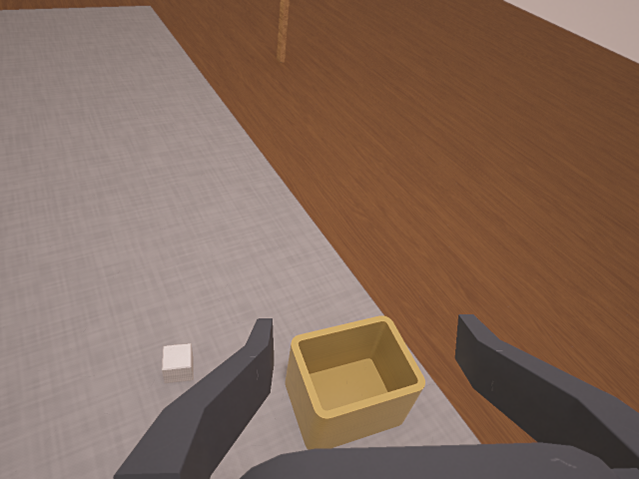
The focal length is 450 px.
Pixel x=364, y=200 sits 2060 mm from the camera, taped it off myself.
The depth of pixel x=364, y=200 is 2060 mm.
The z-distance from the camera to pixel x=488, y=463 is 79 mm.
